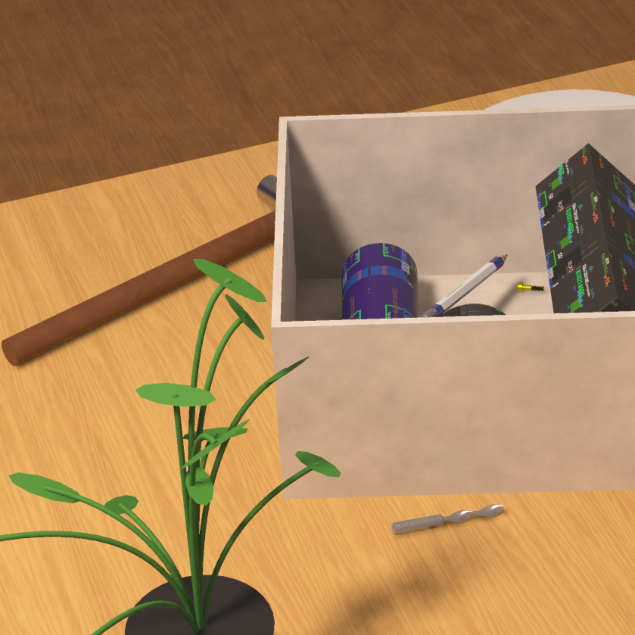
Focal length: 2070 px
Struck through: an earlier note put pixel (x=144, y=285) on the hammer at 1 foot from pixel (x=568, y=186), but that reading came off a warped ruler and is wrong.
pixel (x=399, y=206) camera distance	6 feet
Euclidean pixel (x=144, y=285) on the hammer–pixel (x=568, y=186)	1.3 feet
